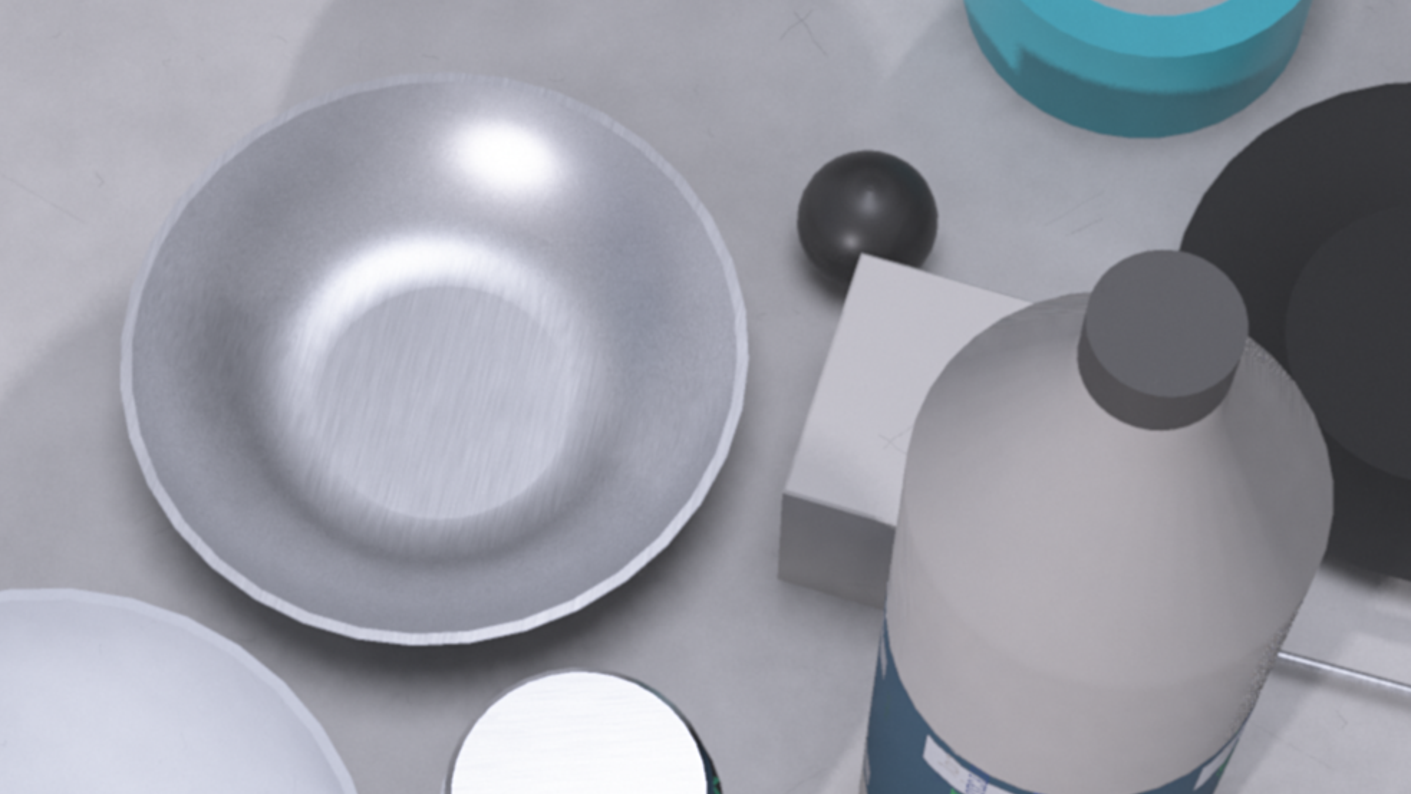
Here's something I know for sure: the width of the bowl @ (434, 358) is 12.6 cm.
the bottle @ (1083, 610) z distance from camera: 50.7 cm
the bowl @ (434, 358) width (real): 12.6 cm
